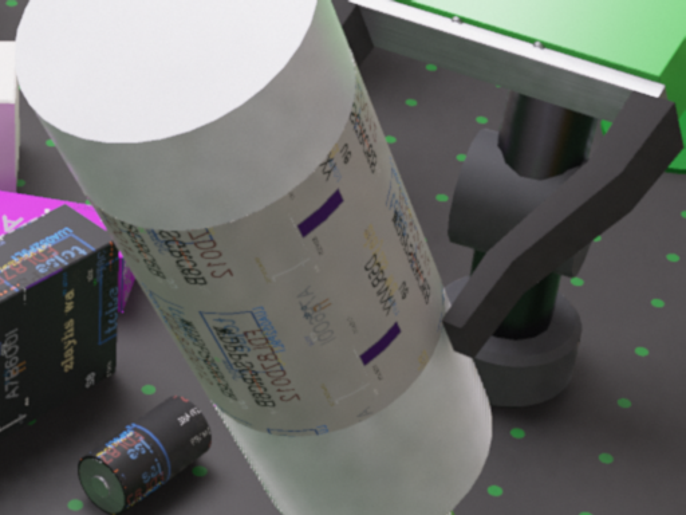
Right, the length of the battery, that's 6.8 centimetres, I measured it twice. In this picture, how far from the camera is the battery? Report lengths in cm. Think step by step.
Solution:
Physical span ~ 6.8 cm (from the question)
Edge pixels: (87, 496), (202, 414)
Span in the image = sqrt((202 - 87)**2 + (496 - 414)**2) = 141 px
Focal length ~ 1980 px
Distance from the camera = focal length * physical span / span in the image = 1980 * 6.8 / 141 = 95.5 cm
